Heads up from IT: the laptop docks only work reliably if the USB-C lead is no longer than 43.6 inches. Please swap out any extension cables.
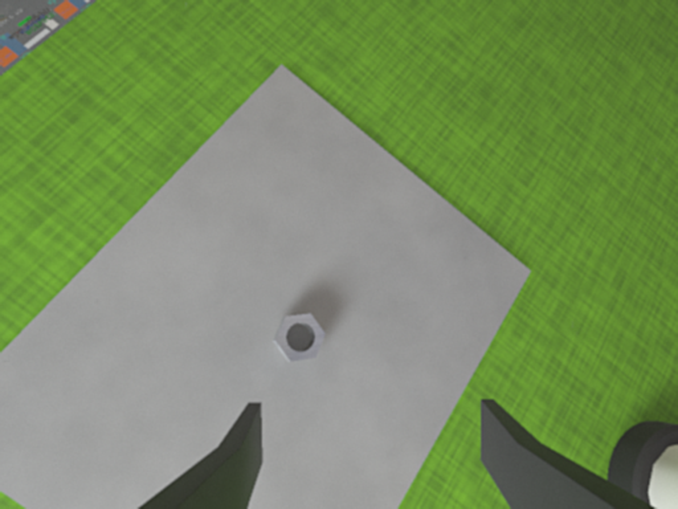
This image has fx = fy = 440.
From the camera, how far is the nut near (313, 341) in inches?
approx. 10.1 inches

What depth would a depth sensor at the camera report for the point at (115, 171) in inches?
approx. 10.2 inches

